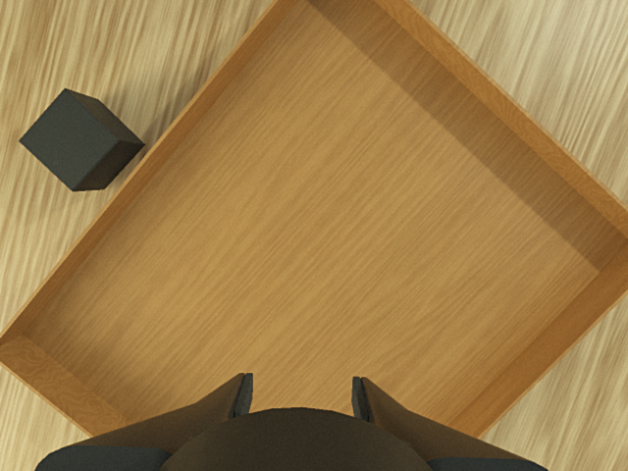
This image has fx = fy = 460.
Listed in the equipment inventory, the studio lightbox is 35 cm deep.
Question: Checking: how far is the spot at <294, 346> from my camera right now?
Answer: 31.1 cm

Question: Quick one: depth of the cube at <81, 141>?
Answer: 25.9 cm

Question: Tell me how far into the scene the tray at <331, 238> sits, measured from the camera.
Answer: 30.1 cm

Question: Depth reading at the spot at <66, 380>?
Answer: 30.8 cm

